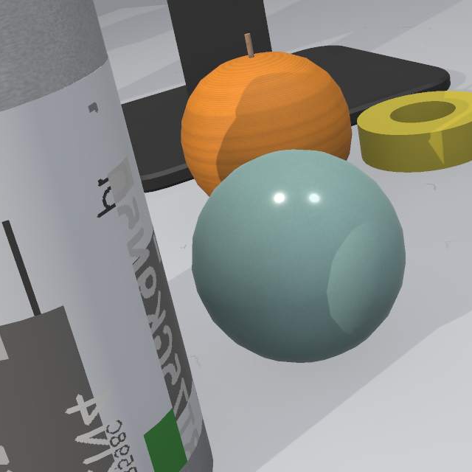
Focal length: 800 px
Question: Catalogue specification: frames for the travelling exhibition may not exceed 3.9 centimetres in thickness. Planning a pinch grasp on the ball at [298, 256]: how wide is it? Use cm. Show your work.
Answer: Depth ~ 23.8 cm
Edge pixels: (192, 256), (405, 256)
Size in the image = 405 - 192 = 213 px
Actual size = depth * size in the image / focal length = 23.8 * 213 / 800 = 6.3 cm
